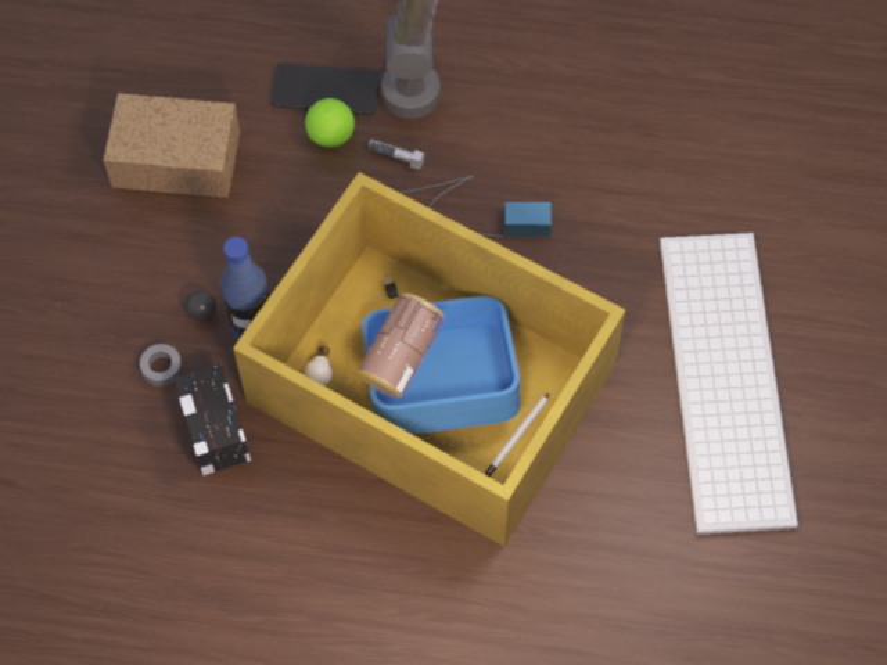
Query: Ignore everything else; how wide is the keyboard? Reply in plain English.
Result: The width of the keyboard is 0.13 m.
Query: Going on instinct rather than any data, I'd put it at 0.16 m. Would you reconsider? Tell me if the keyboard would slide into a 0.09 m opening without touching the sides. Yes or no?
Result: no
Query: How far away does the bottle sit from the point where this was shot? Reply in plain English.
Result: Seen from the camera, the bottle lies at a depth of 2.38 m.
